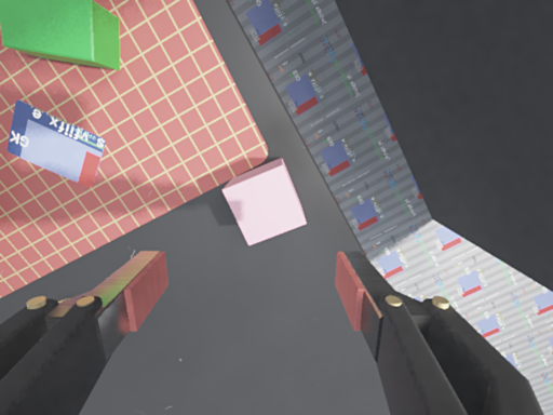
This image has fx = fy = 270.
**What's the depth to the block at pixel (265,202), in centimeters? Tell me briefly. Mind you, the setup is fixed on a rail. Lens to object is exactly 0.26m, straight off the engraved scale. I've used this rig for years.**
Seen from the camera, the block at pixel (265,202) lies at a depth of 26 centimeters.

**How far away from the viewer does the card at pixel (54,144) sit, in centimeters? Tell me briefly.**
The camera is separated from the card at pixel (54,144) by 30.5 centimeters.

